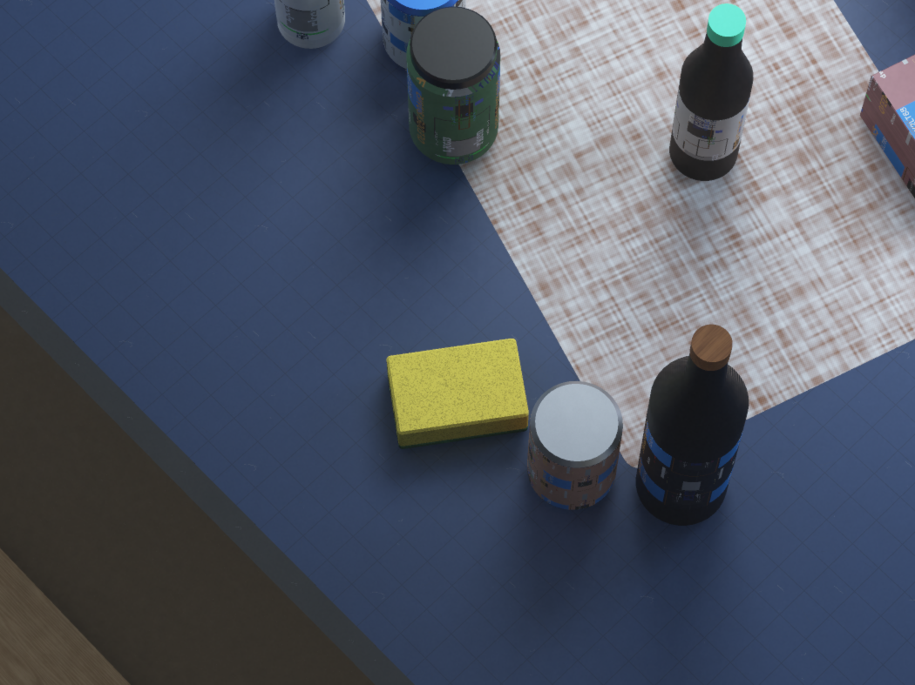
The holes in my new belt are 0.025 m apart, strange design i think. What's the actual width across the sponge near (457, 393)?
0.08 m
